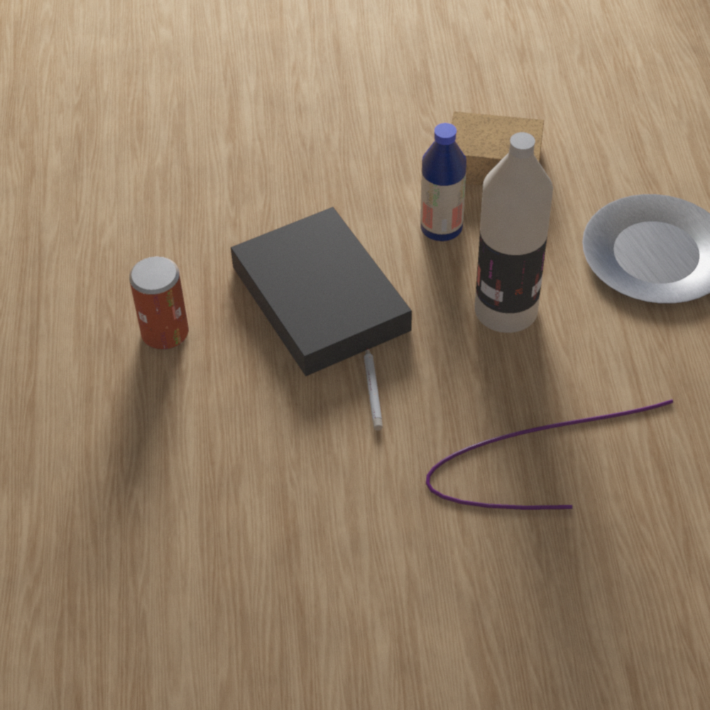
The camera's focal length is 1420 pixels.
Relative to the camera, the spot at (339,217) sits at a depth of 6.7ft.
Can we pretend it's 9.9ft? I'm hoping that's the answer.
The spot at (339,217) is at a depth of 6.7ft.
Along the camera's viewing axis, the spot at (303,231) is 6.6ft out.
